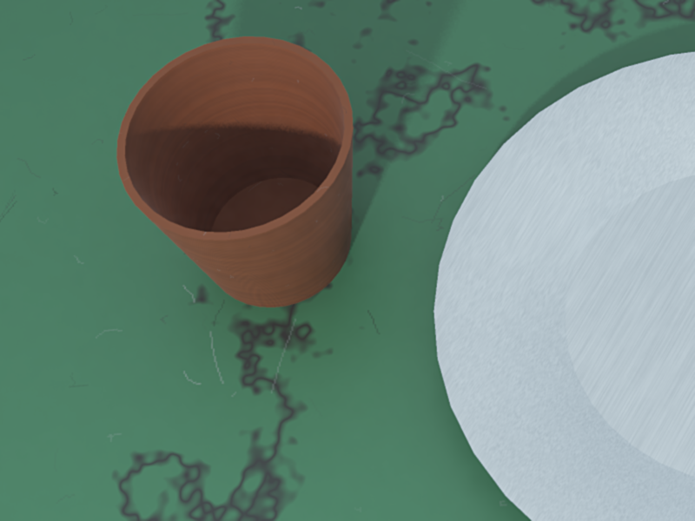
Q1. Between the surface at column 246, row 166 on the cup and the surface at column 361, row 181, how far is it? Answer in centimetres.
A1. ~4.7 cm

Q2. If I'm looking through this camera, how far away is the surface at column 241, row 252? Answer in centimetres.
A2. I'd estimate 49.2 cm.

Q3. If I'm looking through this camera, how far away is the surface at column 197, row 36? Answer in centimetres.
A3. 62.2 cm.

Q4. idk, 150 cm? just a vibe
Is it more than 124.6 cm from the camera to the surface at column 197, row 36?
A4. no

